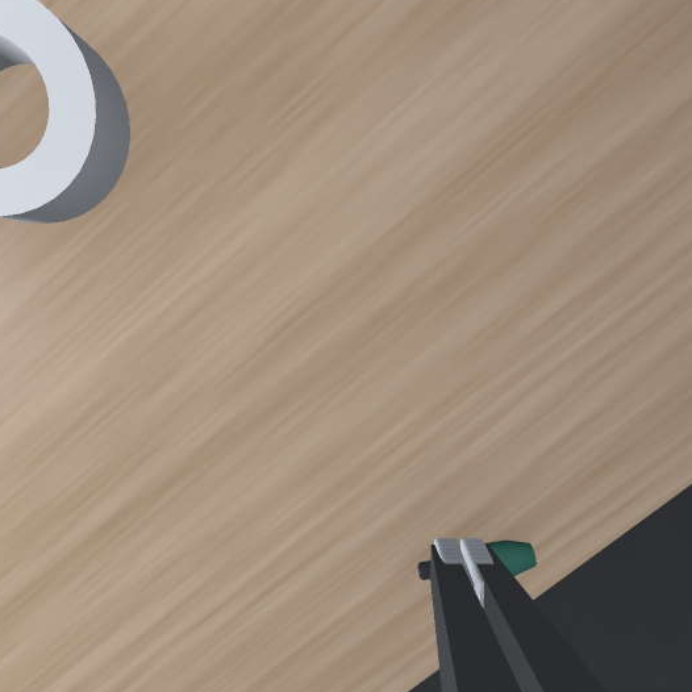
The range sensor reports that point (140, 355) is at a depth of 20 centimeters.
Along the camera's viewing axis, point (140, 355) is 20 centimeters out.
